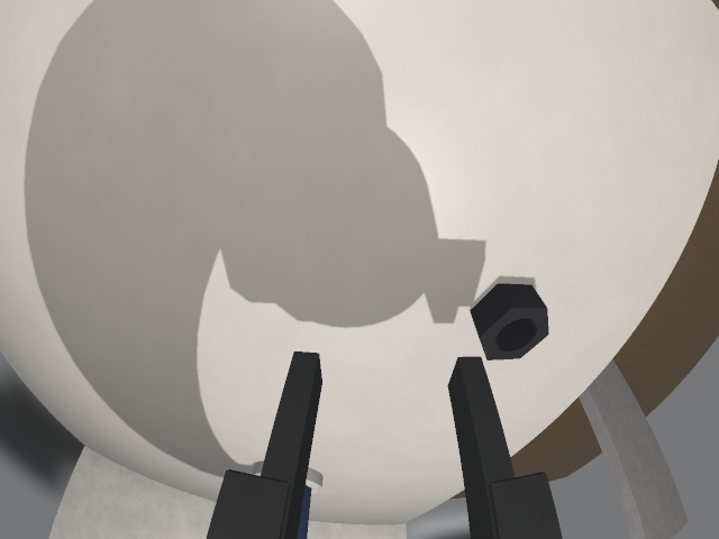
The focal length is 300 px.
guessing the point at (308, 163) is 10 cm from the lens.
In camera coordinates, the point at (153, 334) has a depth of 17.7 cm.
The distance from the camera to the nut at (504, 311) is 13.2 cm.
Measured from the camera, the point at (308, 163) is 11.5 cm away.
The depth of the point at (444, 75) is 9.4 cm.
